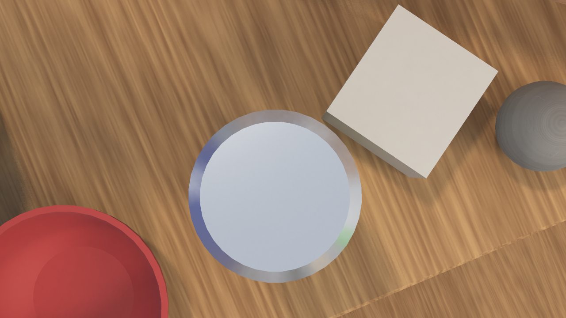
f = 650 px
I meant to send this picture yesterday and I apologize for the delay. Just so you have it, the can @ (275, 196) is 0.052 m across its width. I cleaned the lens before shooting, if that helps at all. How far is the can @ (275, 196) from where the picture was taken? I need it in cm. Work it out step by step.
Actual size = 5.2 cm (as stated)
Edges: (188, 196), (361, 196)
Size in pixels = 361 − 188 = 173 px
Depth = focal length × actual size ÷ size in pixels = 650 × 5.2 ÷ 173 = 19.5 cm
